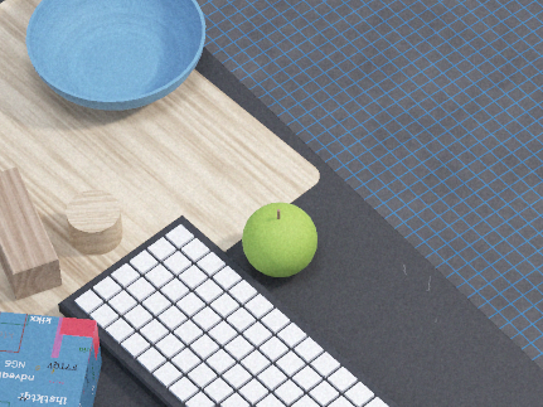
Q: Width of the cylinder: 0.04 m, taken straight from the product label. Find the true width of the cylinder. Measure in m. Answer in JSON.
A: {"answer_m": 0.04}
